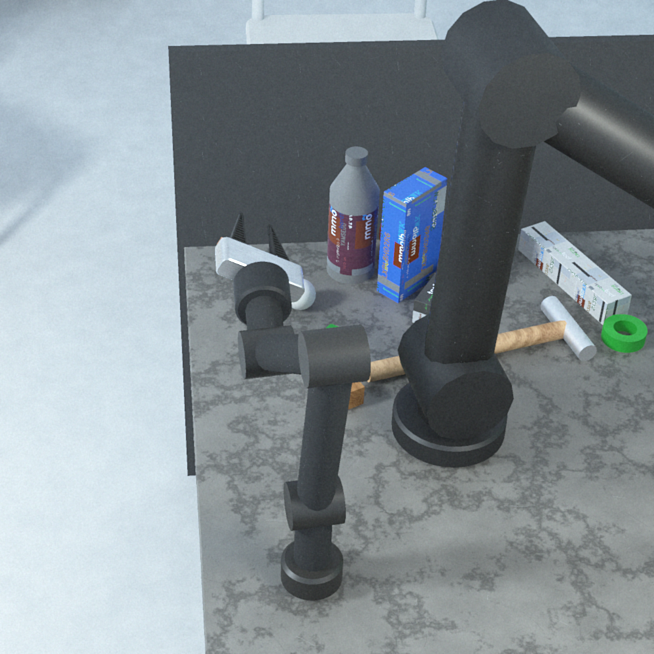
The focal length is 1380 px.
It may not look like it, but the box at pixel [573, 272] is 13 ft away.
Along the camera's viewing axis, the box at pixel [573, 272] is 13 ft out.
